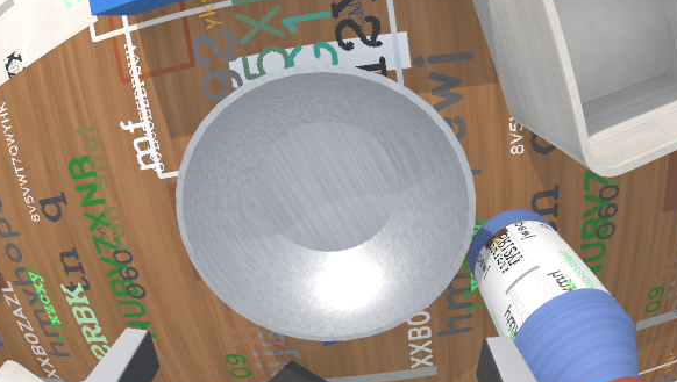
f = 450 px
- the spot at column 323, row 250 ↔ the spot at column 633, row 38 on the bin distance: 19.3 centimetres
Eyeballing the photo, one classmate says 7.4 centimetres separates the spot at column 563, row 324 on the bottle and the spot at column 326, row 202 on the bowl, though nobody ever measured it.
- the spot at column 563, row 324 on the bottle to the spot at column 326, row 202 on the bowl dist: 12.3 centimetres
